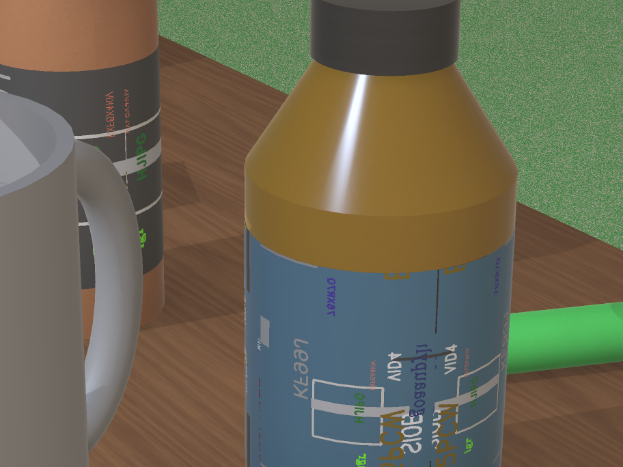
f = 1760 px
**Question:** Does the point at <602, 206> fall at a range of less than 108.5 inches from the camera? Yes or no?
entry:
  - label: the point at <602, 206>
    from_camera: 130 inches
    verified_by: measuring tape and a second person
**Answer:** no

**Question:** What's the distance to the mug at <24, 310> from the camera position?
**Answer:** 14.5 inches

